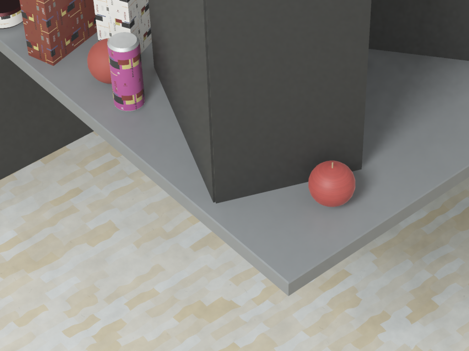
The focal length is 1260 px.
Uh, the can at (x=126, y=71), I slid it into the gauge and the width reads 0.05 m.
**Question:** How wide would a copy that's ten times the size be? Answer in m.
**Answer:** 0.5 m

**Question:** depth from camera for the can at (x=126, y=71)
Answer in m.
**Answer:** 2.03 m

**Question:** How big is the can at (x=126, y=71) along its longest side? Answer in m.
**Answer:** 0.14 m

